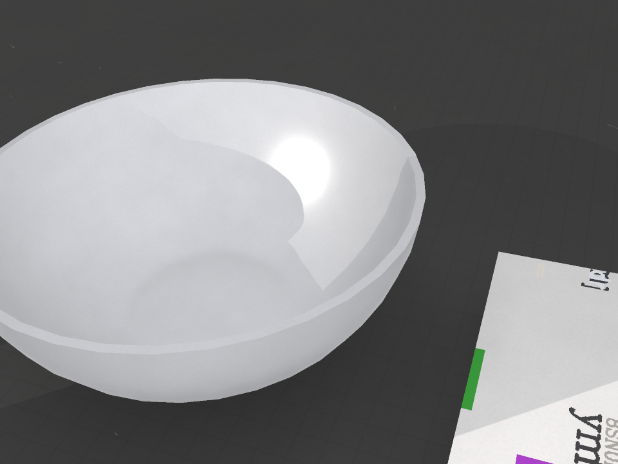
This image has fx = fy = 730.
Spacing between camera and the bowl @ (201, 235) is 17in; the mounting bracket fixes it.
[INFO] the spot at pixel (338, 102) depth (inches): 16
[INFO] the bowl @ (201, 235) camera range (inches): 17
